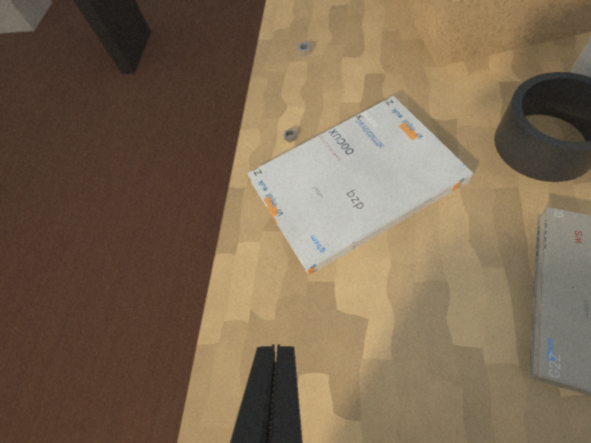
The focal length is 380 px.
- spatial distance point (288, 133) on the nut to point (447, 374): 283 millimeters
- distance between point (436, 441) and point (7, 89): 2402 millimeters
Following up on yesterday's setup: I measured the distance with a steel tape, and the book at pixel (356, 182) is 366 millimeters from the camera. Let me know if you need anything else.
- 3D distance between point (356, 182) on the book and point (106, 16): 1739 millimeters
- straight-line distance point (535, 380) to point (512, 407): 27 millimeters
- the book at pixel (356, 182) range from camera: 366 millimeters
